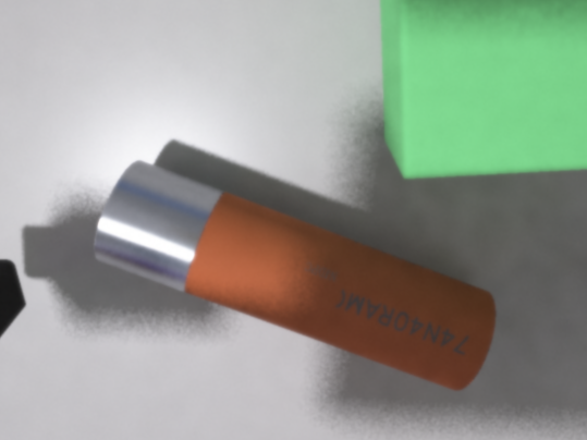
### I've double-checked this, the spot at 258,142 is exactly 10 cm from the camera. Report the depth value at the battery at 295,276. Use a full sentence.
The battery at 295,276 is at a depth of 8.7 cm.

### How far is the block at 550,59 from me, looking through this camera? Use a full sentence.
The camera depth at the block at 550,59 is 6 cm.

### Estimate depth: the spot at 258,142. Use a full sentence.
The z-distance from the camera to the spot at 258,142 is 10 cm.

